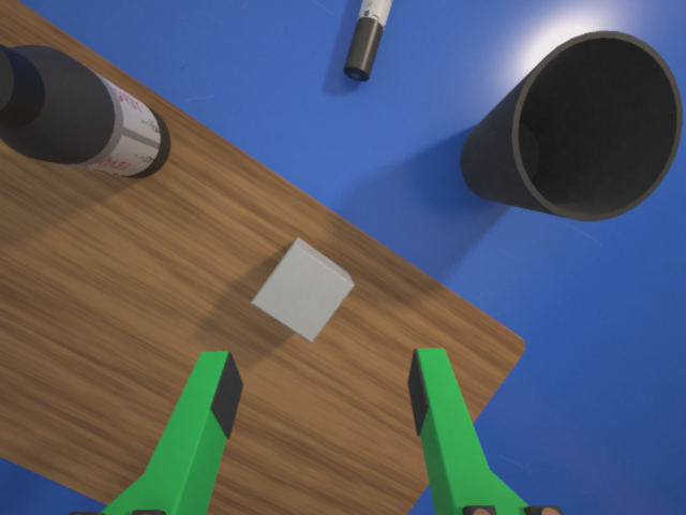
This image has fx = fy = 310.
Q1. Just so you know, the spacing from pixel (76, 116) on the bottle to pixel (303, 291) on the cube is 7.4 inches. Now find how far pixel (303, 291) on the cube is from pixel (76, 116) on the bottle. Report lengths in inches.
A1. 7.4

